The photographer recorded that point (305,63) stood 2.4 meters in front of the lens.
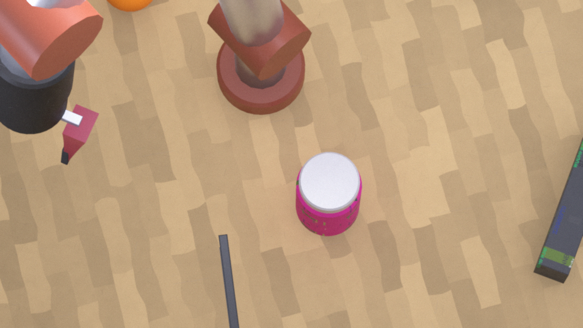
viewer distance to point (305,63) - 2.4 meters
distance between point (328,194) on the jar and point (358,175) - 0.04 meters
